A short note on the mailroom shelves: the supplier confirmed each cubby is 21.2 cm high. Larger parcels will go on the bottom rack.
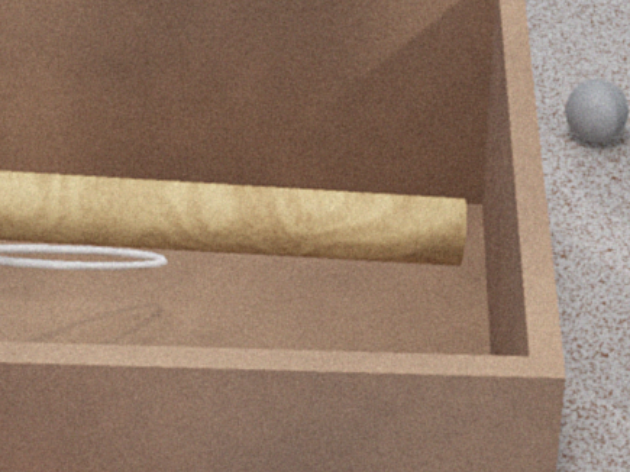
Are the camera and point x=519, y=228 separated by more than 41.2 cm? yes
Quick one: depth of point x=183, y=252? 85 cm
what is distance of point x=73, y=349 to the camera 59 cm
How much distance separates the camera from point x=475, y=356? 58.8 cm
